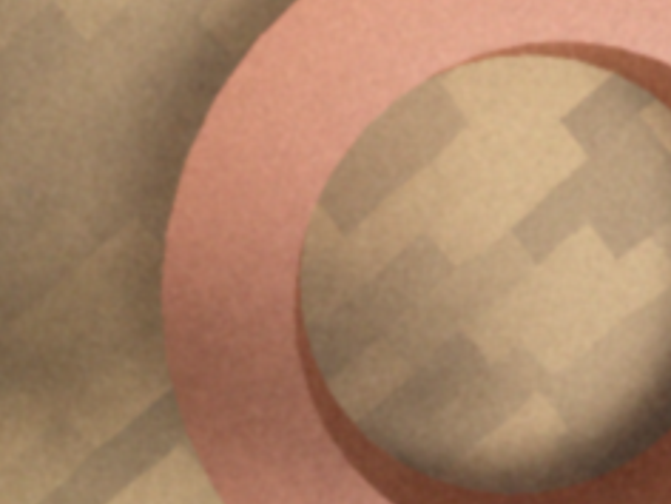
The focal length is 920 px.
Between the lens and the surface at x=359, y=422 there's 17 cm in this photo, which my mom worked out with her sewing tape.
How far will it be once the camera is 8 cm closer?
9 cm
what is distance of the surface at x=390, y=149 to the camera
16.4 cm
